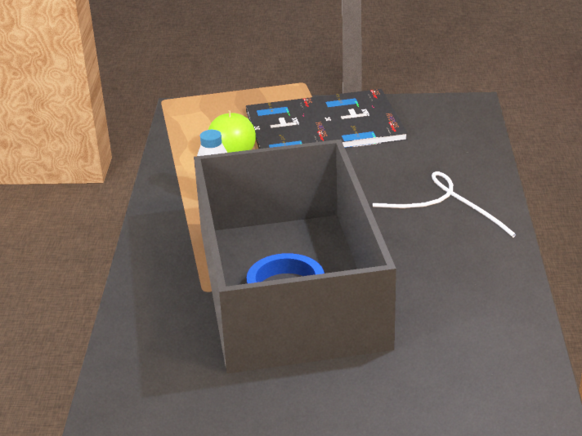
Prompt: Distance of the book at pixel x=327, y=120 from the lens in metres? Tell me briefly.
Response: 1.73 metres, roughly.

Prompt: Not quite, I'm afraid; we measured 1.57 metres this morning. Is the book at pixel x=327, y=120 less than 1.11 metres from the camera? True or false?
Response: false

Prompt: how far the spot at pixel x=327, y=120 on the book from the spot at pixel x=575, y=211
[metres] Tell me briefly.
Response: 1.21 metres

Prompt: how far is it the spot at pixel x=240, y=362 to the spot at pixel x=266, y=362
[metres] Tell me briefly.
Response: I get 0.03 metres.

